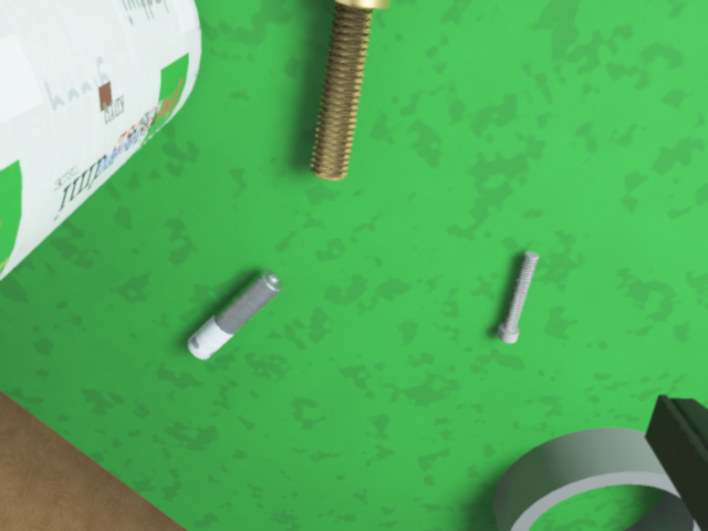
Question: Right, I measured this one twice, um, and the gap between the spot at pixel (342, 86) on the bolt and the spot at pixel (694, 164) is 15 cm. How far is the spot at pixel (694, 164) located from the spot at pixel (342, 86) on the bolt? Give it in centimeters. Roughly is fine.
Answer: 15 cm

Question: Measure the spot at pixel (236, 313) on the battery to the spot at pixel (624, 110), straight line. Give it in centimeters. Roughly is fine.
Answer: 18 cm

